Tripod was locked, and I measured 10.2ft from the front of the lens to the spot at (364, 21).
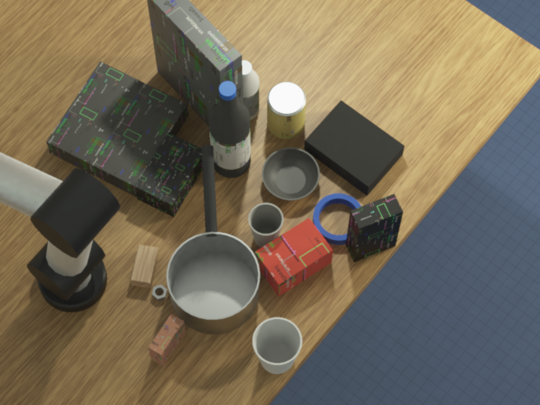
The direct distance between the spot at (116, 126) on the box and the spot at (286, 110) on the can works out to 1.2ft.
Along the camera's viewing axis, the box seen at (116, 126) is 9.7ft out.
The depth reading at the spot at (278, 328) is 9.1ft.
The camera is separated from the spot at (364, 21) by 10.2ft.
